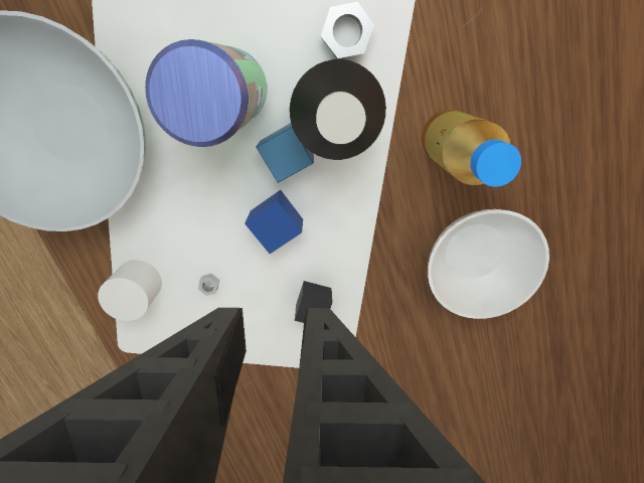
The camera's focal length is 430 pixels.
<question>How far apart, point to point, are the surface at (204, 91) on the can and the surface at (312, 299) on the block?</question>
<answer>About 23.3 cm</answer>
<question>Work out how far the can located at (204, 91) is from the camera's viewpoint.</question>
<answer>About 27.2 cm</answer>
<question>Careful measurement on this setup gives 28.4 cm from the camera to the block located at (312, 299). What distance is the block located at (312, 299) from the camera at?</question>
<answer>28.4 cm</answer>
